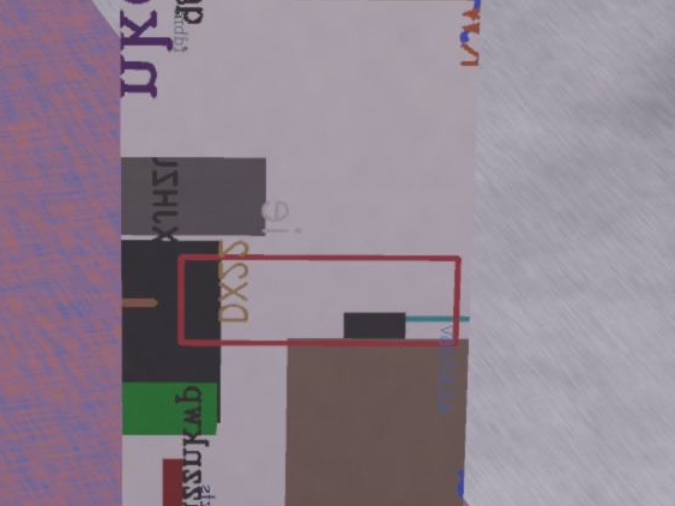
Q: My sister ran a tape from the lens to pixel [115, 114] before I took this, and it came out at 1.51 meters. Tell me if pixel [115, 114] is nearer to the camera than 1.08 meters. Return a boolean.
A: False
